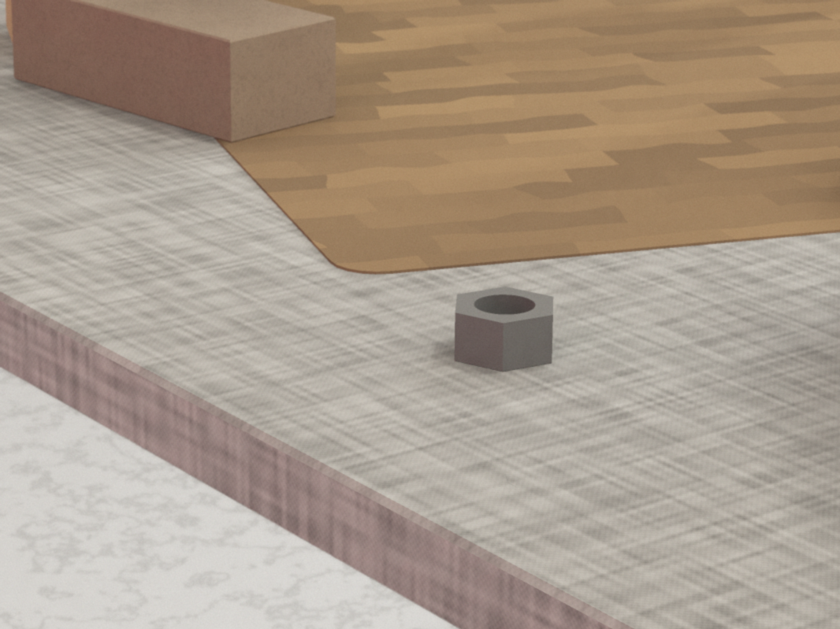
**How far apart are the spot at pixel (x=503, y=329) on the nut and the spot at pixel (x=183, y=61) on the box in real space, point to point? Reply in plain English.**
~30.9 cm

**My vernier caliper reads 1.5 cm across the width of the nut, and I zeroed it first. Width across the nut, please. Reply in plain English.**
1.5 cm

